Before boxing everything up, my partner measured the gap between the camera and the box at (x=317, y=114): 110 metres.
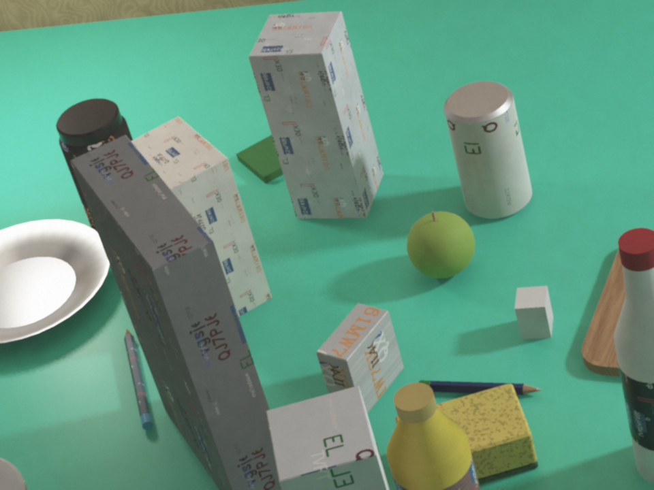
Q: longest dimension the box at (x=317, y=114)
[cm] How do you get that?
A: 110 metres can't be right, so I'll go by the picture.
Distance from the camera ≈ 184.7 cm
Edge pixels: (289, 13), (342, 218)
Size in the image = sqrt((342 - 289)^2 + (218 - 13)^2) = 212 px
Focal length ≈ 1900 px
Physical size = distance from the camera * size in the image / focal length = 184.7 * 212 / 1900 = 20.6 cm
